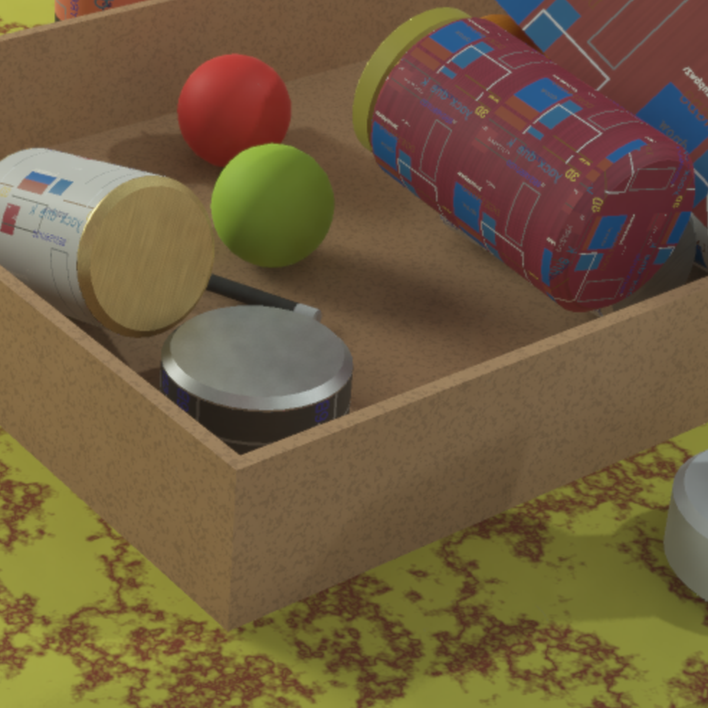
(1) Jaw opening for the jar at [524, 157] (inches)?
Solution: 3.4 in
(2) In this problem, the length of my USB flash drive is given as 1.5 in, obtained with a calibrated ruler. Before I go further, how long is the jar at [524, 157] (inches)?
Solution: 6.5 in
